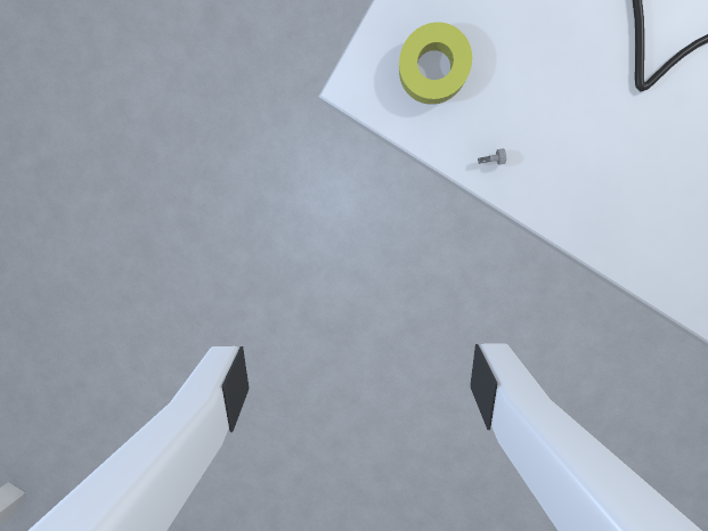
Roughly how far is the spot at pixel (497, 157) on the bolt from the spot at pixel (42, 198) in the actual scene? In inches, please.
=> Around 53.8 inches.
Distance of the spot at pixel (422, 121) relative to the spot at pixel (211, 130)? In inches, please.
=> Around 35.9 inches.
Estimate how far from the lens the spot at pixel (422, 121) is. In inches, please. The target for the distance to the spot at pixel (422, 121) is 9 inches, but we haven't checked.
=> Around 14.9 inches.
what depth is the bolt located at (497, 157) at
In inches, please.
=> Around 14.4 inches.
